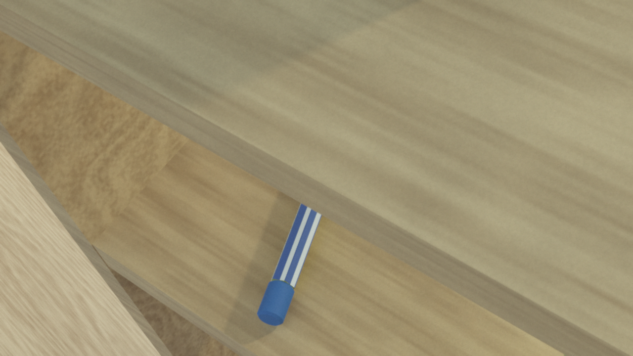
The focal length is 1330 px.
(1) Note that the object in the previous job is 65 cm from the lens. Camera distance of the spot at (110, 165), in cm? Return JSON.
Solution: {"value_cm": 52.5}
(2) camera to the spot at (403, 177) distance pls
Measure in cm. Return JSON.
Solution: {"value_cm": 29}
